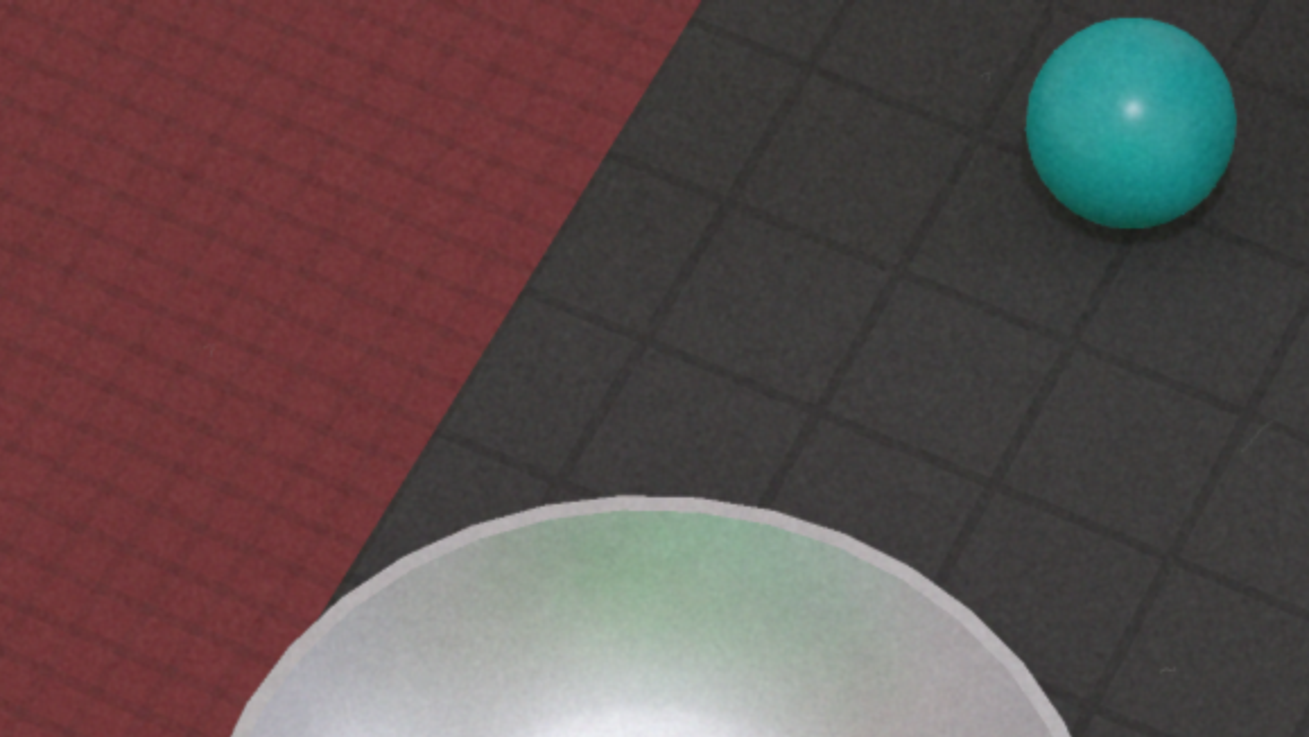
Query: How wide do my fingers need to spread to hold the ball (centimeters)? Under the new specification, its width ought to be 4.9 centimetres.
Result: 3.9
